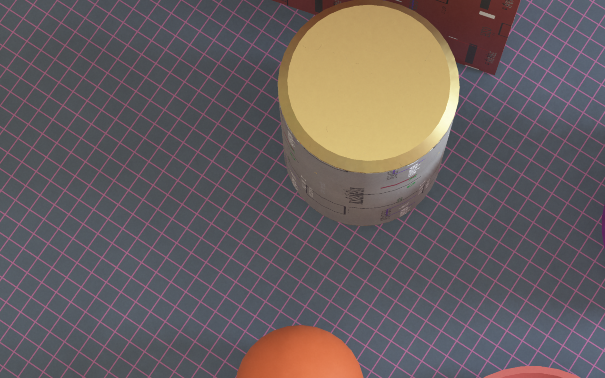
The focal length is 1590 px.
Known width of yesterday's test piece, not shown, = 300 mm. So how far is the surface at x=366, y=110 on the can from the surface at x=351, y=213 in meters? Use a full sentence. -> Measured in 3D, the distance from the surface at x=366, y=110 on the can to the surface at x=351, y=213 is 0.084 m.
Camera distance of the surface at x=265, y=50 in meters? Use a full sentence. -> Relative to the camera, the surface at x=265, y=50 sits at a depth of 0.764 m.
